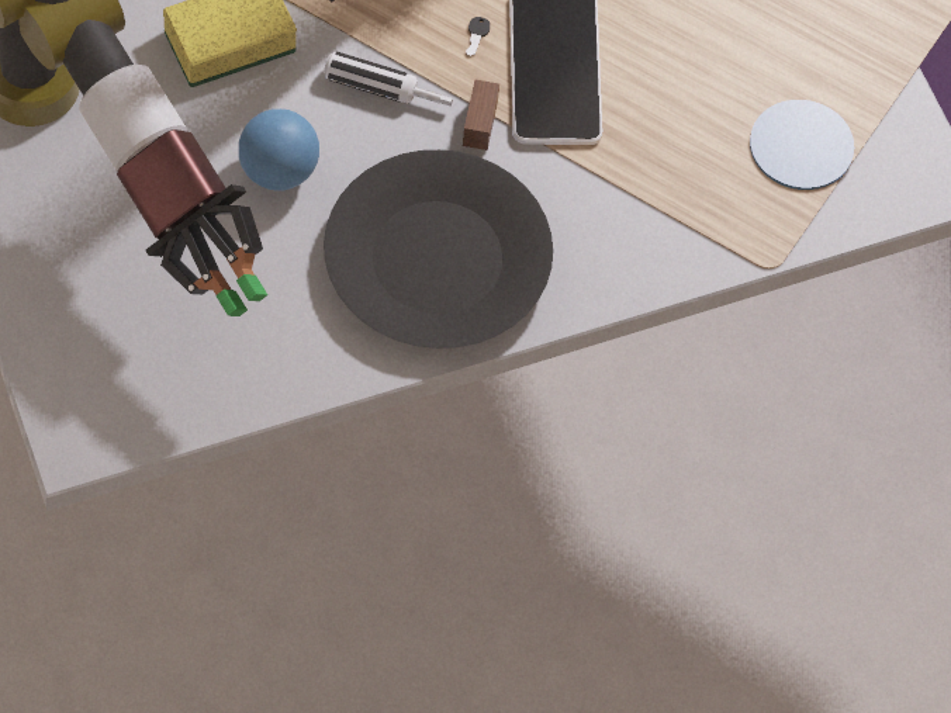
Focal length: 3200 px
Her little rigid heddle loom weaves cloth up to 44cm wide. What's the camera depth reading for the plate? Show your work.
Physical span ~ 18.4 cm
Opposite edges: (324, 248), (552, 248)
Span in the image = 552 - 324 = 228 px
Depth = focal length * physical span / span in the image = 3200 * 18.4 / 228 = 258.2 cm
